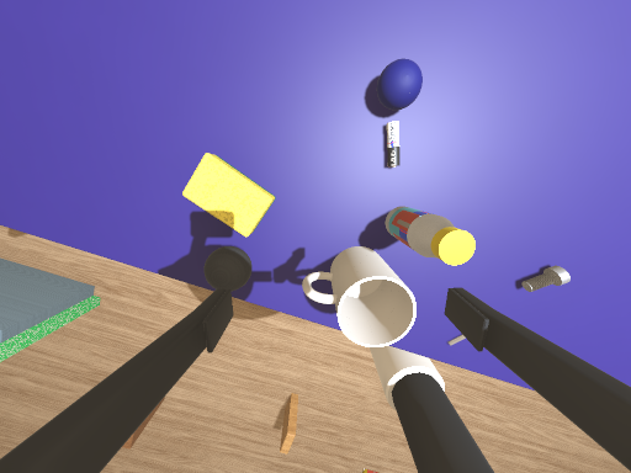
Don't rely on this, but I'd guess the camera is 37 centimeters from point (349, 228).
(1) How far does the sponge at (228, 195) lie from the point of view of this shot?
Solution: Depth: 27.4 centimeters.
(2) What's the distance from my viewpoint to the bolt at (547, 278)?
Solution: About 31.4 centimeters from the camera.
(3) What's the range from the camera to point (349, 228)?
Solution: 31.3 centimeters, roughly.
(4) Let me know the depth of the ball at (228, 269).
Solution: Estimated at 26.9 centimeters.
